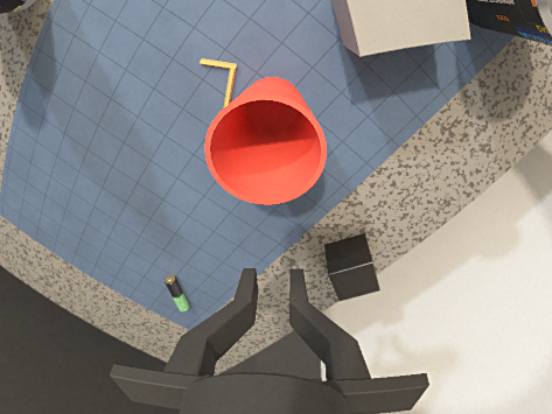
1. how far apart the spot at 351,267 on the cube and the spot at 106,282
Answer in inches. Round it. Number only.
12
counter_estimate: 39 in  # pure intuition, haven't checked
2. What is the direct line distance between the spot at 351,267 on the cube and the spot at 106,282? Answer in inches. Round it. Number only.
12
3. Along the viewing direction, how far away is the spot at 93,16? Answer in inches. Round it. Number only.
8
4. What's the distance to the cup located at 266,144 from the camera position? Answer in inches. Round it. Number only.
9
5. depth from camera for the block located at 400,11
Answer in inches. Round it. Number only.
6
